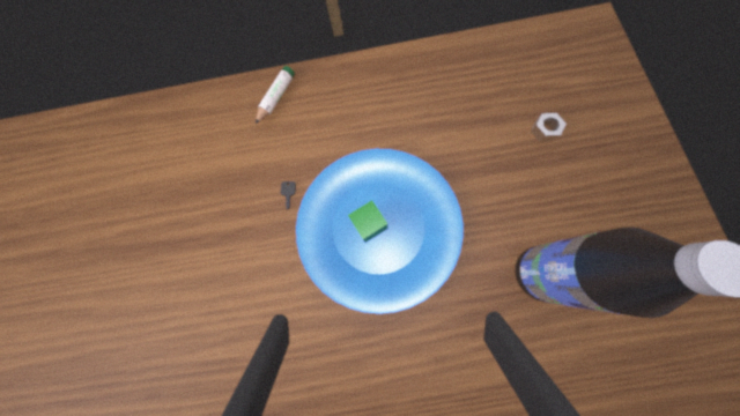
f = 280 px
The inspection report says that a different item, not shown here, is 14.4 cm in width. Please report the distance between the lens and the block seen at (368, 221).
Roughly 32.6 cm

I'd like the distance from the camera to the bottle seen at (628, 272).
Roughly 18.8 cm

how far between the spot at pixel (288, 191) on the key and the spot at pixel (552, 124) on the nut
Roughly 37 cm

